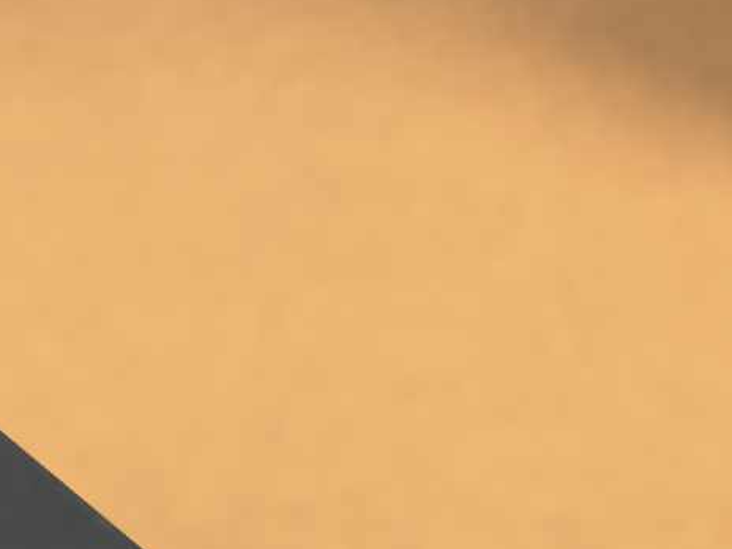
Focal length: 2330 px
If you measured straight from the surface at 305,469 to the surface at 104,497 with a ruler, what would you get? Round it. 4 centimeters.
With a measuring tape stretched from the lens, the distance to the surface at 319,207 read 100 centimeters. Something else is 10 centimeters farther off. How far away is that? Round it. 110 centimeters.
